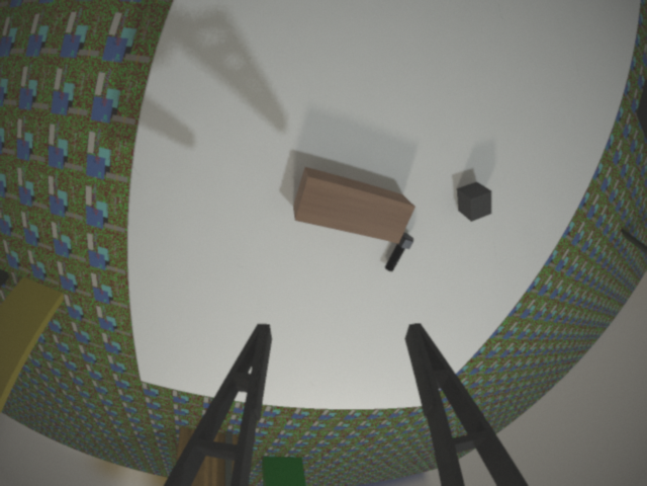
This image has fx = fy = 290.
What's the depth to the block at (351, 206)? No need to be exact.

21 cm

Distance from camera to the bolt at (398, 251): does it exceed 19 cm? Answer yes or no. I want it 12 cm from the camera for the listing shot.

yes

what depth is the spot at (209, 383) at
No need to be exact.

34 cm

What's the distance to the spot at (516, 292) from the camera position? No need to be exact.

35 cm

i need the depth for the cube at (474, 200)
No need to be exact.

23 cm

